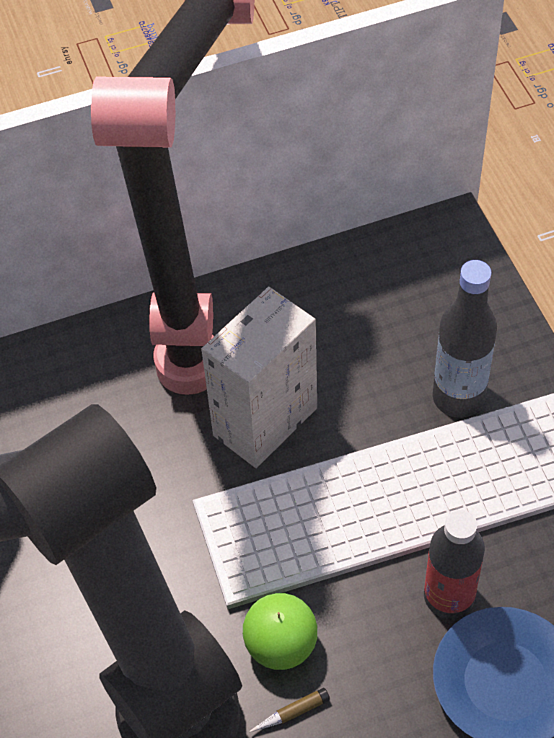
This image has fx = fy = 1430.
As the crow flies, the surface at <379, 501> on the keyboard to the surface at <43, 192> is 0.49 m.
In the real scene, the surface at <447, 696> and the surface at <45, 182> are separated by 0.67 m, point to point.
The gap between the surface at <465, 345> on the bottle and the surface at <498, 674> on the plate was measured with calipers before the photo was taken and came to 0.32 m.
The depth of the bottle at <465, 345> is 1.41 m.
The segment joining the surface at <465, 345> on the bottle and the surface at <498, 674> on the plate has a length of 0.32 m.
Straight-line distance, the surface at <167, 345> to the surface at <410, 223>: 0.35 m.
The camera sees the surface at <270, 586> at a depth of 1.41 m.
